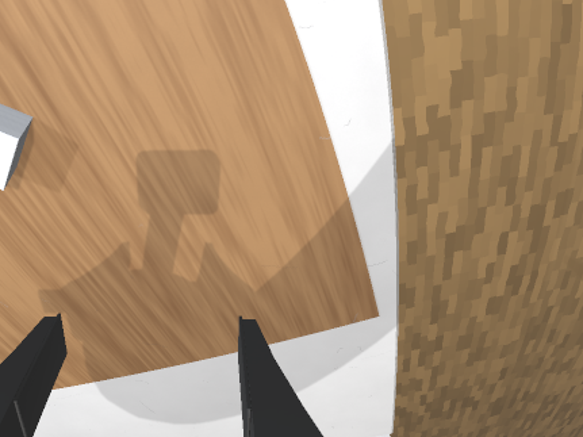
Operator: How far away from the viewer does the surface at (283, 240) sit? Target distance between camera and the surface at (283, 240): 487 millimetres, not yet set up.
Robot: around 257 millimetres
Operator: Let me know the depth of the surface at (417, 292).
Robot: around 1559 millimetres
